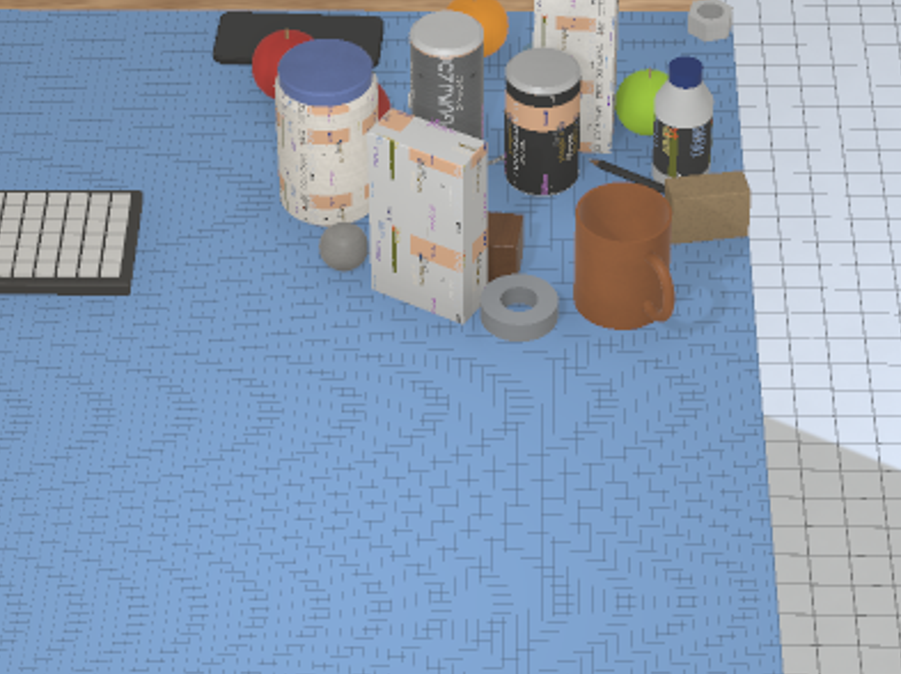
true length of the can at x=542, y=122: 0.13 meters
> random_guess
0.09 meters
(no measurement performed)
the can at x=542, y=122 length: 0.13 meters
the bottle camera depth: 2.84 meters
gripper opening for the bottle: 0.05 meters
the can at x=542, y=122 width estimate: 0.06 meters
